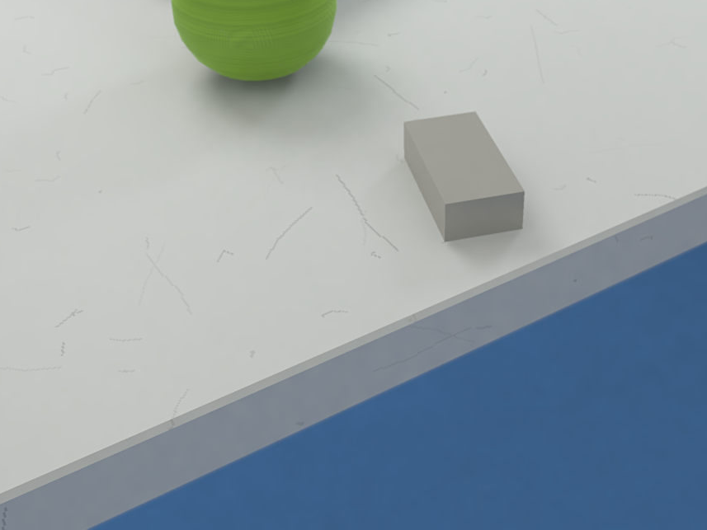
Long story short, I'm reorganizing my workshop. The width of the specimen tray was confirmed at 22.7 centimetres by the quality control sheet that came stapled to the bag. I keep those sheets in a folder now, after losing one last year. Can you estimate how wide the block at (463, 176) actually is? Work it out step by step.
Distance ≈ 43.5 cm
Edge pixels: (422, 194), (503, 156)
Span in pixels = sqrt((503 - 422)^2 + (194 - 156)^2) = 89 px
Focal length ≈ 1130 px
True span = distance * span in pixels / focal length = 43.5 * 89 / 1130 = 3.4 cm
